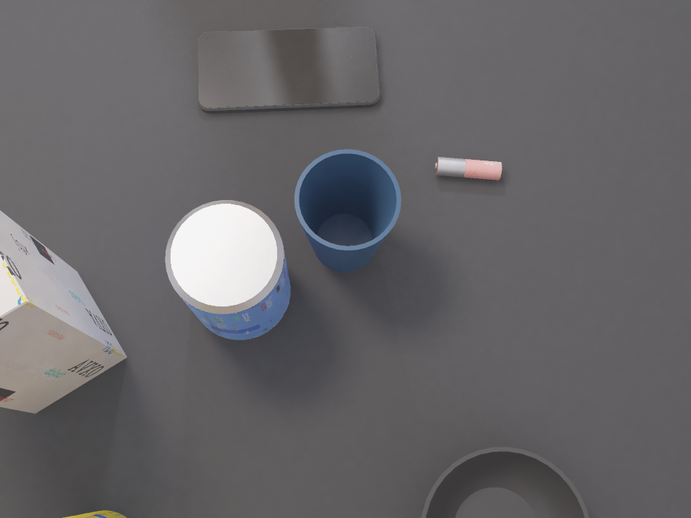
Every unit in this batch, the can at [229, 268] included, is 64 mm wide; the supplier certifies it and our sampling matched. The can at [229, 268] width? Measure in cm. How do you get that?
True size ~ 6.4 cm, as given
Answer: 6.4 cm
